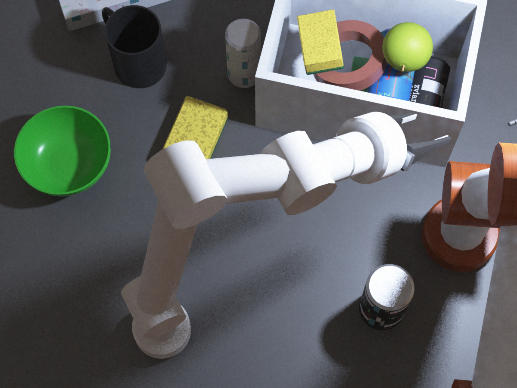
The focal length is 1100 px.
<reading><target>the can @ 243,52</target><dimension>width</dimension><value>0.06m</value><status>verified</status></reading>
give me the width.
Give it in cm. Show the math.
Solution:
Actual size = 6.0 cm (your figure)
There's nothing to calculate: the width is 6.0 cm.
